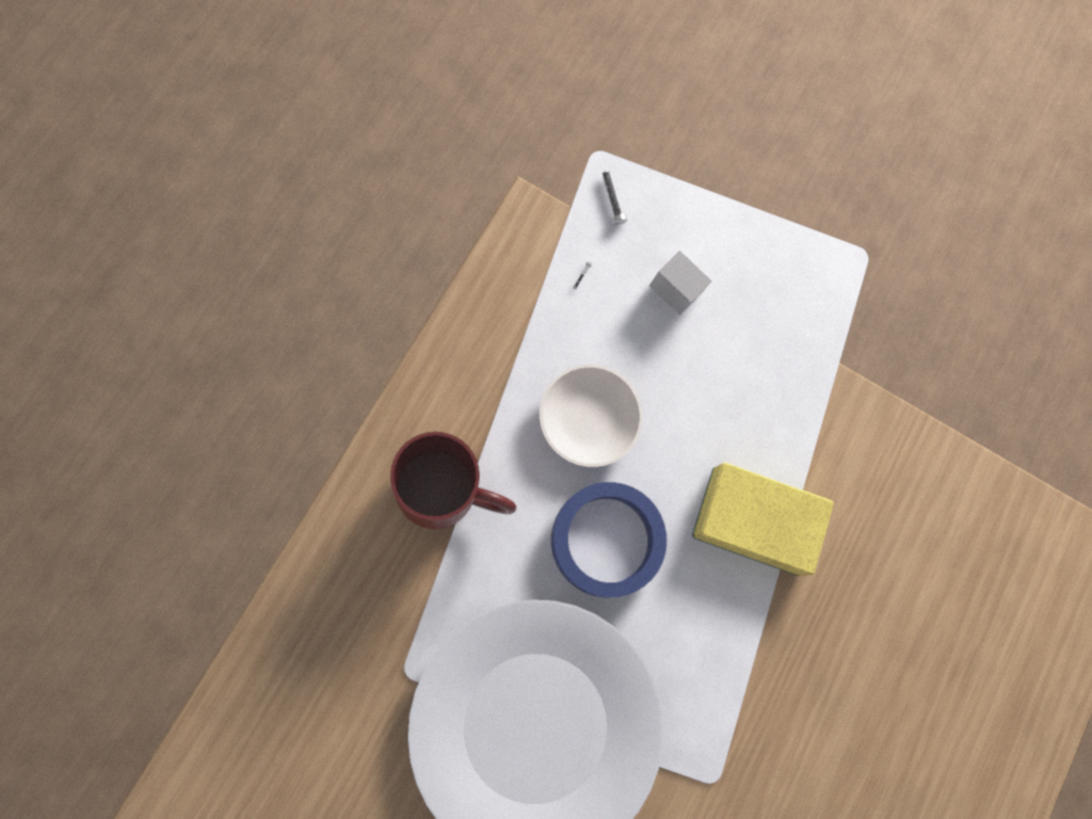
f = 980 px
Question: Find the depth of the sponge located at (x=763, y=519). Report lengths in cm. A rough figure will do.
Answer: 88

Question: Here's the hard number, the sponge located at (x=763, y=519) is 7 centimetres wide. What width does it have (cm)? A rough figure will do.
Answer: 7

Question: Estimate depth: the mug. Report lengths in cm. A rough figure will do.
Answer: 83

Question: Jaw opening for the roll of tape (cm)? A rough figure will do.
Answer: 10

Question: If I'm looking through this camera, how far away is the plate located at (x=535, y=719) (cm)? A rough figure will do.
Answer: 80

